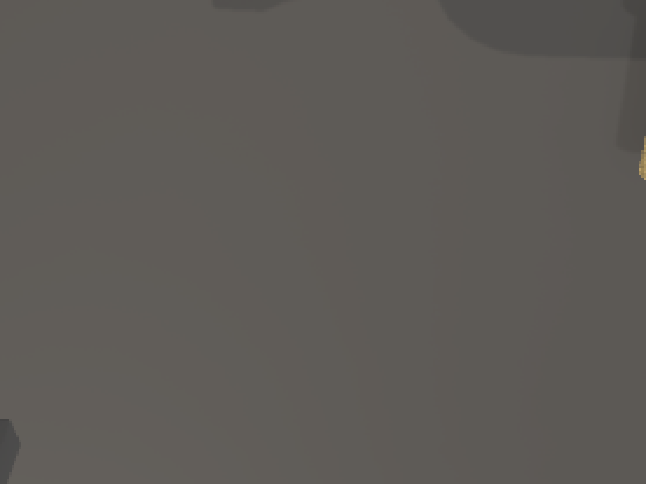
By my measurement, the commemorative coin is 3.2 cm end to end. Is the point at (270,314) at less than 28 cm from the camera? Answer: yep
